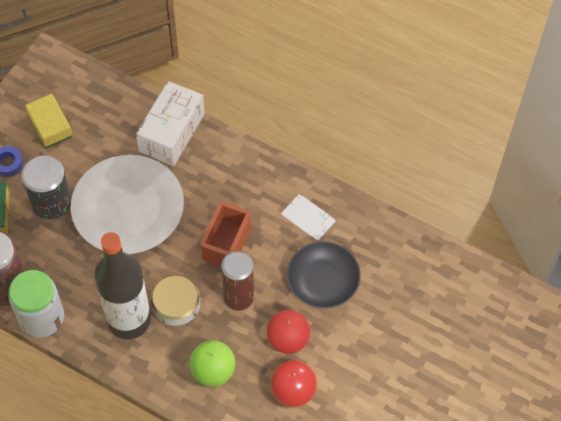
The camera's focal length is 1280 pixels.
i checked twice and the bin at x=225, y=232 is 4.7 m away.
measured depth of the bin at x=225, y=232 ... 4.7 m
